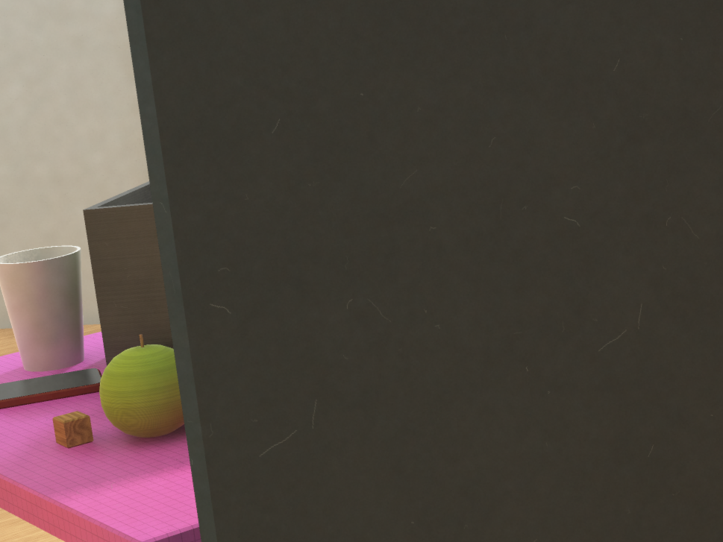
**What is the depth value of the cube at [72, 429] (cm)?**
The depth at the cube at [72, 429] is 129 cm.

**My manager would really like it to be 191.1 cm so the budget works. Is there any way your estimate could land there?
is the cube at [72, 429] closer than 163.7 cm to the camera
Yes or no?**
Yes.

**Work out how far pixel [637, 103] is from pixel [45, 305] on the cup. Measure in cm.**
Straight-line distance, pixel [45, 305] on the cup to pixel [637, 103]: 68.6 cm.

